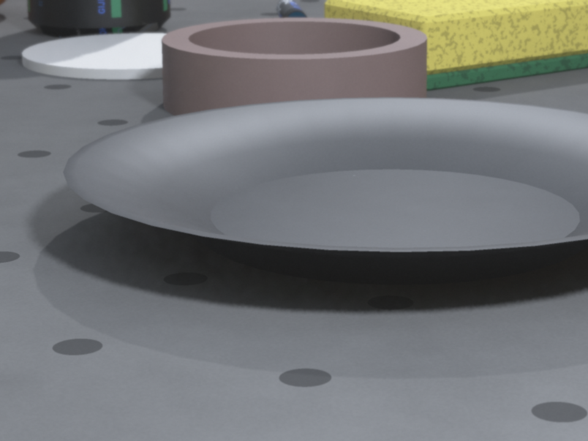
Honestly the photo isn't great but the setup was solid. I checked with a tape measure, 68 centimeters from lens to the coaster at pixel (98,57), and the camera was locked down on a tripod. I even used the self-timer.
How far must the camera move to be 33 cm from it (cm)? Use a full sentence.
That would be 35 cm.
